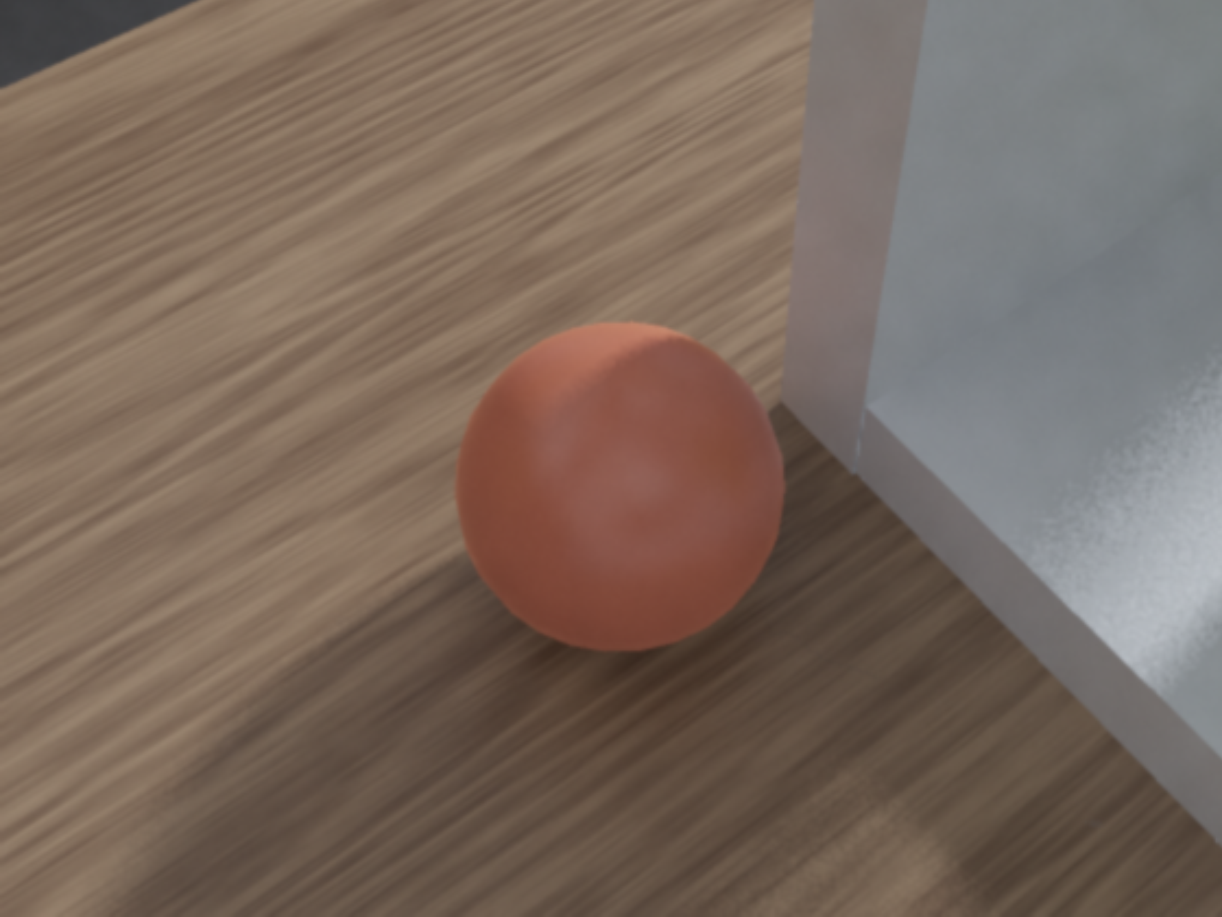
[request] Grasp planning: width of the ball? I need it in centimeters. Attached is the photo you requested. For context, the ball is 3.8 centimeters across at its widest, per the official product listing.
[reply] 3.8 centimeters
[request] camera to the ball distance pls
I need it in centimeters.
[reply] Depth: 17.5 centimeters.
